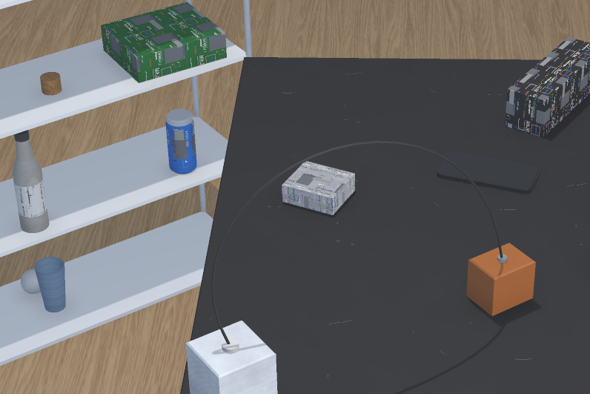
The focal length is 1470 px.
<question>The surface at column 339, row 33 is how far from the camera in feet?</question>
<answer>approx. 14.7 feet</answer>
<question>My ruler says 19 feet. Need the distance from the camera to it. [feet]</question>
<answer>19 feet</answer>
